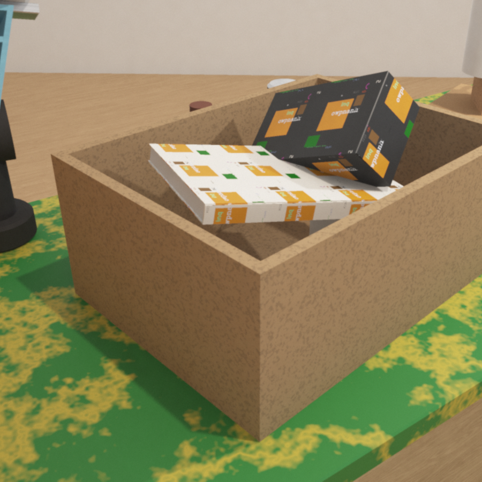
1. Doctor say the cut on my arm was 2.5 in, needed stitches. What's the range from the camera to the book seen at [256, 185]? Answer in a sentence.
I'd say 23.7 in.
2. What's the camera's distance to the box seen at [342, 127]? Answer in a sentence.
I'd estimate 25.2 in.
